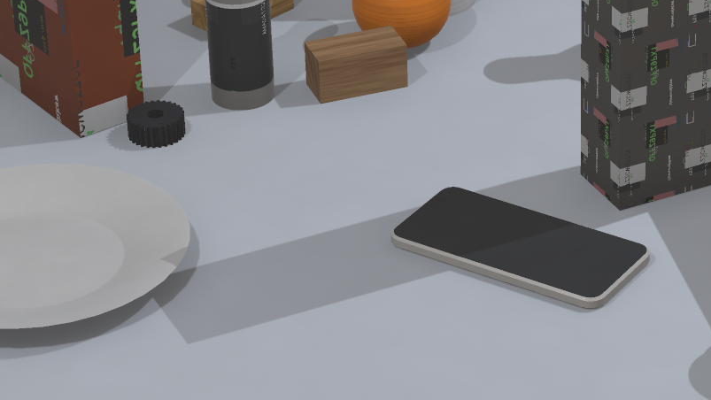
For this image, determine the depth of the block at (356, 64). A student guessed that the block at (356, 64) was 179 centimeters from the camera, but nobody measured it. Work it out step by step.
Actual span: about 4.4 cm
Opposite edges: (350, 34), (362, 94)
Apparent span = sqrt((362 - 350)^2 + (94 - 34)^2) = 61 px
Focal length: about 2810 px
Distance = focal length * actual span / apparent span = 2810 * 4.4 / 61 = 202.7 cm
